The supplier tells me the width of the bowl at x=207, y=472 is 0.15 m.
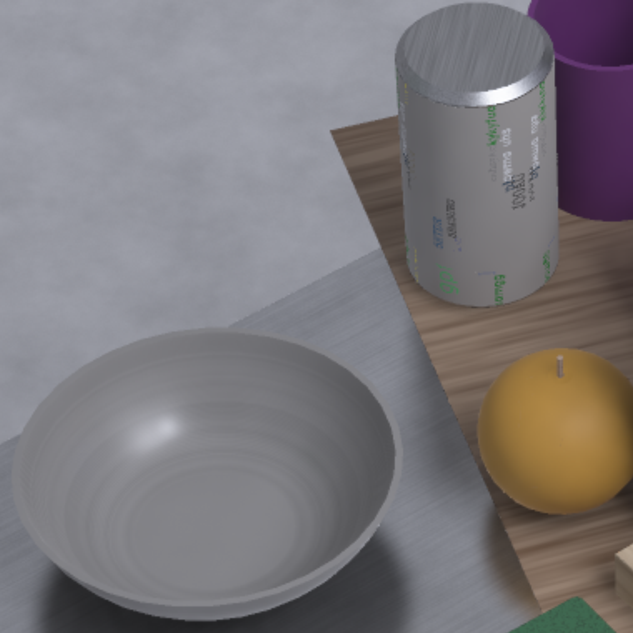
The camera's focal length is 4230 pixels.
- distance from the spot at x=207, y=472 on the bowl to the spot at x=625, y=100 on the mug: 0.23 m
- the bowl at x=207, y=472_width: 0.15 m
